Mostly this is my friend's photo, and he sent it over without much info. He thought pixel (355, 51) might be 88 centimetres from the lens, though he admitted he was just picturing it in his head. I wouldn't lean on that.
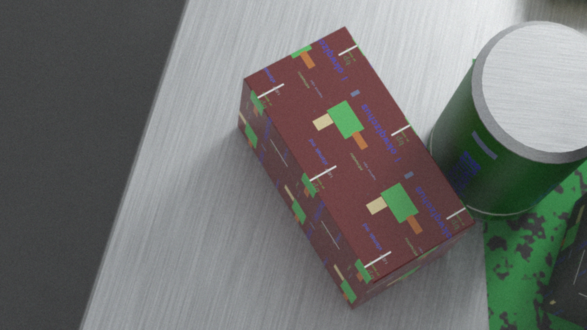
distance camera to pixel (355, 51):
55 centimetres
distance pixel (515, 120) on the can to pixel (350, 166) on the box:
8 centimetres
